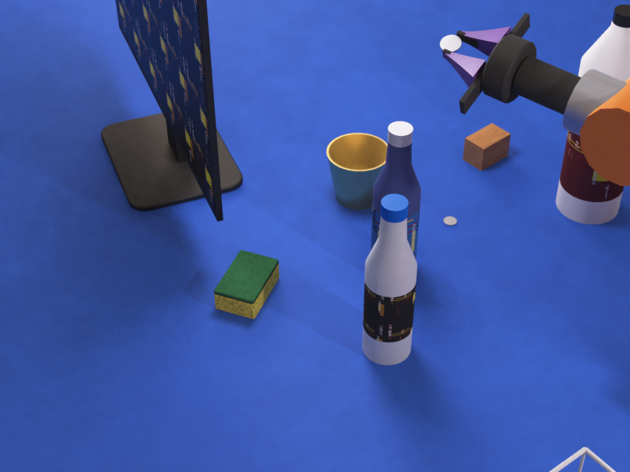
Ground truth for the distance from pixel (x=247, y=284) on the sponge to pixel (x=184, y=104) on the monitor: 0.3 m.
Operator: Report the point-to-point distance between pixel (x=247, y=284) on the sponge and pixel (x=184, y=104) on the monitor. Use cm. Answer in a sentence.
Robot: Between pixel (x=247, y=284) on the sponge and pixel (x=184, y=104) on the monitor, the distance is 30 cm.
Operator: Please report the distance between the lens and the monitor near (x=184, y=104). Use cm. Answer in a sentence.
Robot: The scene depth at the monitor near (x=184, y=104) is 173 cm.
